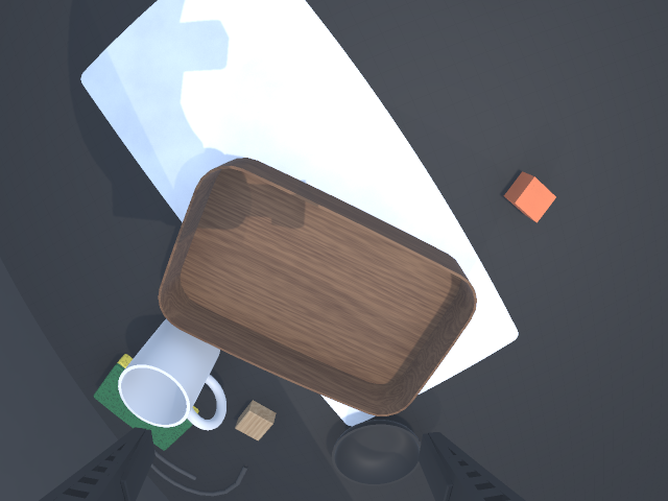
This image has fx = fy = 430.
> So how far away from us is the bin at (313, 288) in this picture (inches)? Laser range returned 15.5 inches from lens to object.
15.5 inches
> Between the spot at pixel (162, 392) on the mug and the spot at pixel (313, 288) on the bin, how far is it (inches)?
7 inches
